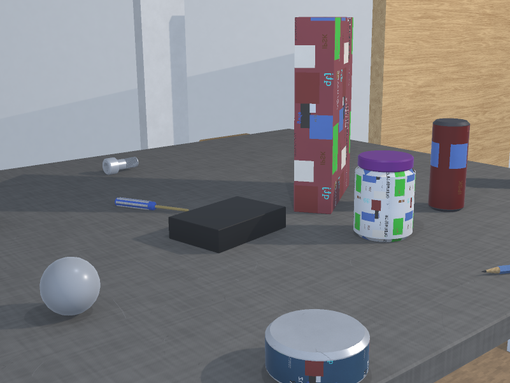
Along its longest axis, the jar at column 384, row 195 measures 0.12 metres.
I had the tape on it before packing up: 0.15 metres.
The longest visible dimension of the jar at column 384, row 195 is 0.15 metres.
